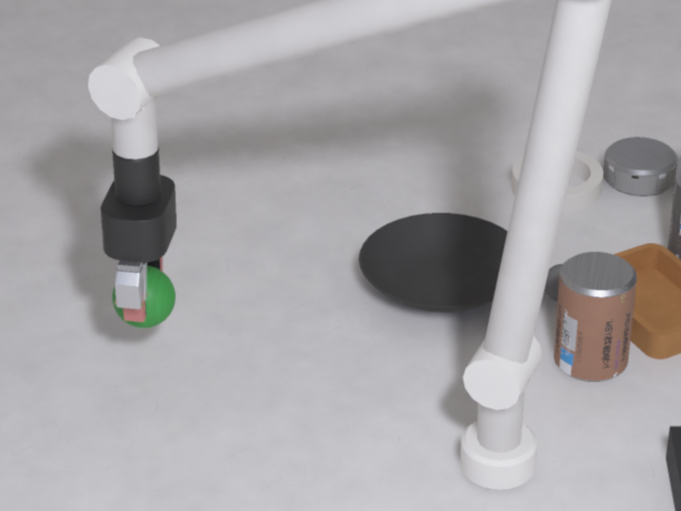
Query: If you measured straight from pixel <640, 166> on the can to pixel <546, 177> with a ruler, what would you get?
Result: about 2 feet
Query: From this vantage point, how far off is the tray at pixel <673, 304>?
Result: about 5.5 feet
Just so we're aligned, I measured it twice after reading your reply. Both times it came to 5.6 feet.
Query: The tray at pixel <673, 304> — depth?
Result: 5.6 feet
